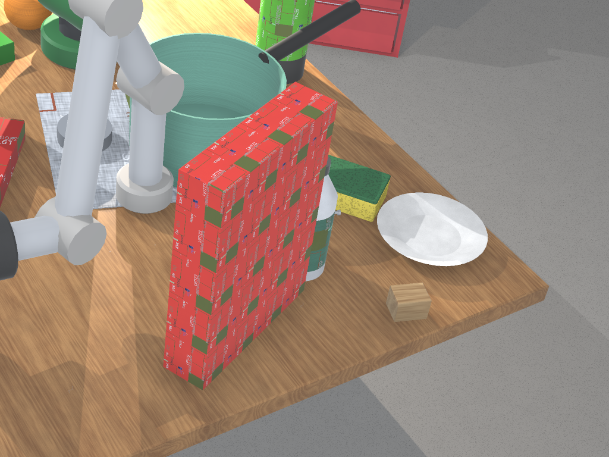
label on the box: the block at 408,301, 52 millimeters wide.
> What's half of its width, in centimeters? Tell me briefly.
That would be 2.6 centimetres.
